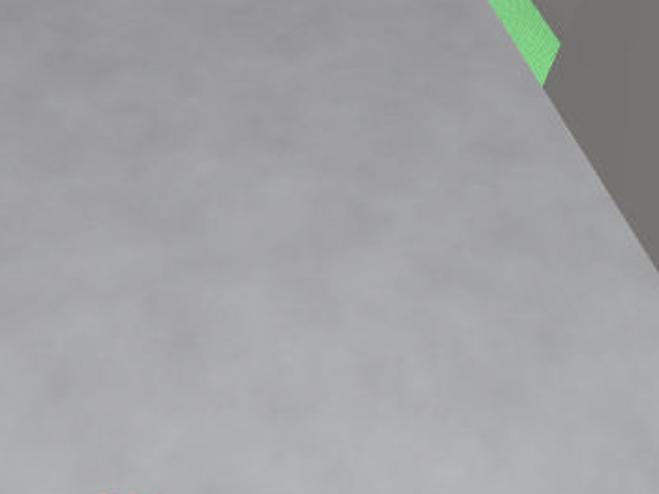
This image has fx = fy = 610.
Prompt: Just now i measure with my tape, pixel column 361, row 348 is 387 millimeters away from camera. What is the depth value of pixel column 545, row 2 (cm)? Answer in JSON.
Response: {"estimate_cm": 204.9}

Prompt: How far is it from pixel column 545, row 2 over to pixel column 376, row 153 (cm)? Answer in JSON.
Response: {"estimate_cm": 182.2}

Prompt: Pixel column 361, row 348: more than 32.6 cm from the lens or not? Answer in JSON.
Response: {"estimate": true}

